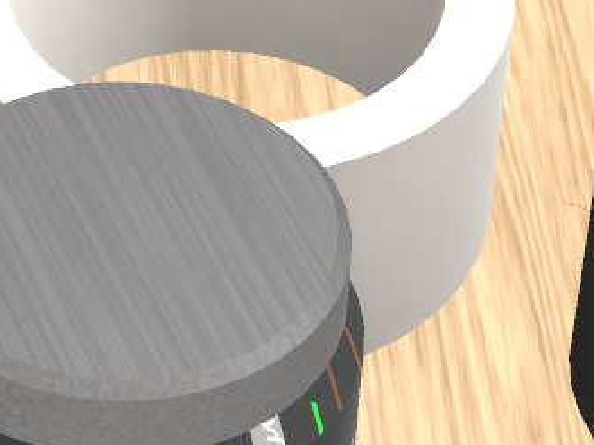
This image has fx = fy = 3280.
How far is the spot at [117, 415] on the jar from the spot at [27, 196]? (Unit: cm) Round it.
The segment joining the spot at [117, 415] on the jar and the spot at [27, 196] has a length of 4 cm.
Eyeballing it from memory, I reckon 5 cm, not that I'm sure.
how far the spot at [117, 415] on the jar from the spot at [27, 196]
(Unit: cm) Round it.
Straight-line distance, the spot at [117, 415] on the jar to the spot at [27, 196]: 4 cm.
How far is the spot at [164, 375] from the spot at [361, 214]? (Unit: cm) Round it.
In the real scene, the spot at [164, 375] and the spot at [361, 214] are separated by 12 cm, point to point.
